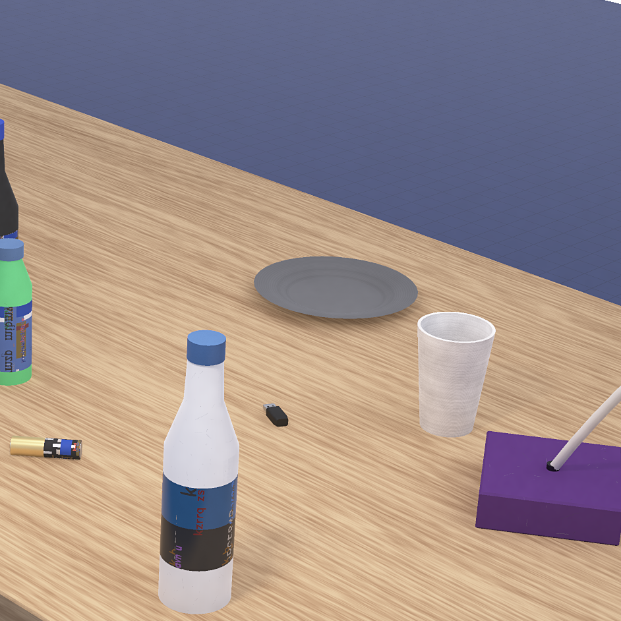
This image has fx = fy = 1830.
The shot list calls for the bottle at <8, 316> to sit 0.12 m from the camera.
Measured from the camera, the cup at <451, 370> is 1.77 m away.
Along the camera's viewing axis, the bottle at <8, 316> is 1.82 m out.
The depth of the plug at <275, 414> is 1.8 m.
